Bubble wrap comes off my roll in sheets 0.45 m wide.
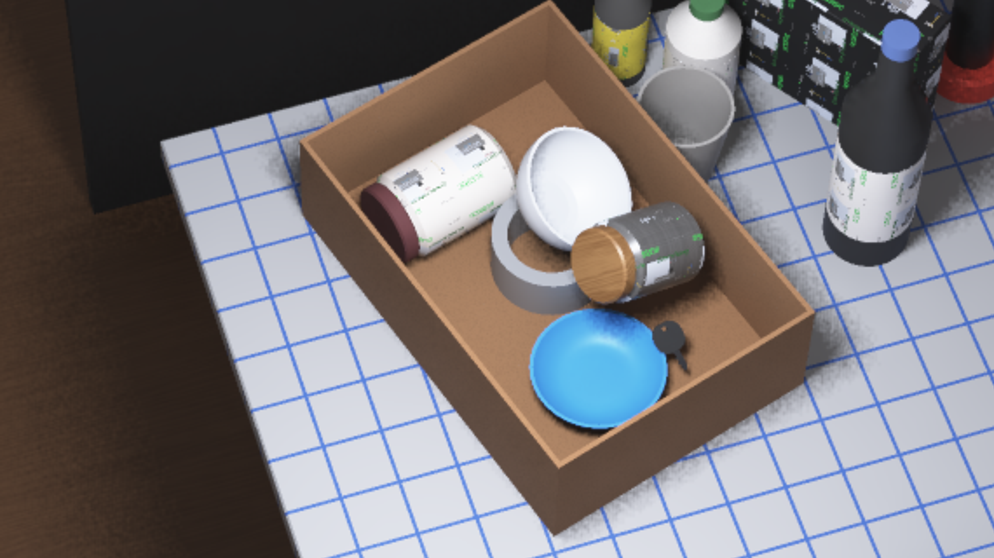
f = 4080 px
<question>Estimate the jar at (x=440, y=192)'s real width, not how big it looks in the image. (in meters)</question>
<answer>0.08 m.</answer>
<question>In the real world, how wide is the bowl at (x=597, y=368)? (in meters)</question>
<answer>0.11 m.</answer>
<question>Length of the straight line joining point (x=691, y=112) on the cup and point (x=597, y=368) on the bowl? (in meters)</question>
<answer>0.26 m.</answer>
